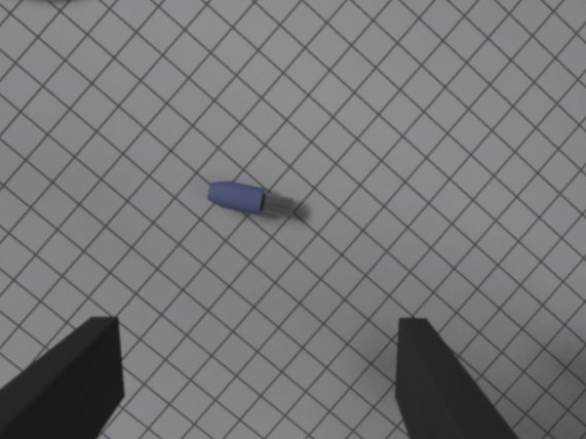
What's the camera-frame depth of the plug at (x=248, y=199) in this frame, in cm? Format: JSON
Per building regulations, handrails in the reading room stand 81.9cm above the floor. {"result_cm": 17.5}
